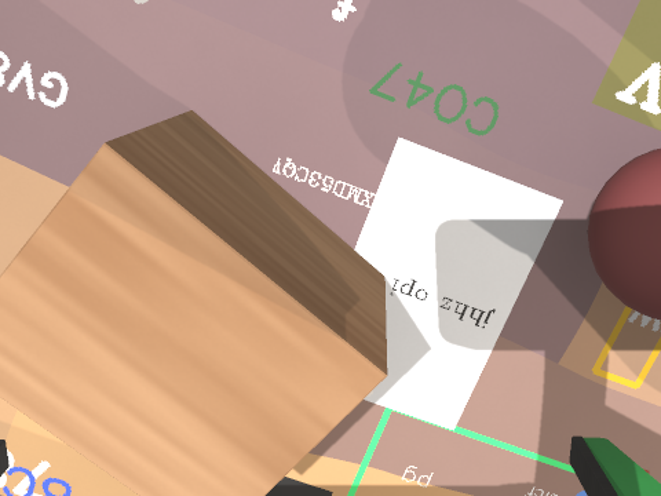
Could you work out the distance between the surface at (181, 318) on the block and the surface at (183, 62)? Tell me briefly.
Around 70 mm, point to point.
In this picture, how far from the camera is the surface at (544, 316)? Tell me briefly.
I'd estimate 175 mm.
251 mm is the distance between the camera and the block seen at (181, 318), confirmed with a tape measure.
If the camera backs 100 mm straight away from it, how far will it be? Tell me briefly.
It works out to 351 mm.
